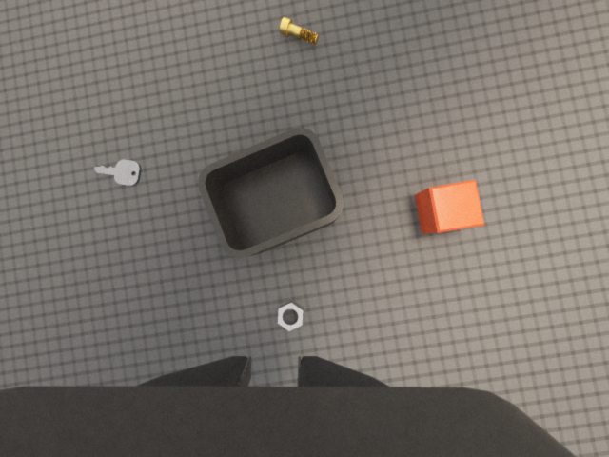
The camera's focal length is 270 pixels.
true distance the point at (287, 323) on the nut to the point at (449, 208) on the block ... 5.8 inches.
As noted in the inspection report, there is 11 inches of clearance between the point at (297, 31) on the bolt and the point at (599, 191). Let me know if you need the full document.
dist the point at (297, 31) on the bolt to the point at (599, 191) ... 11 inches.
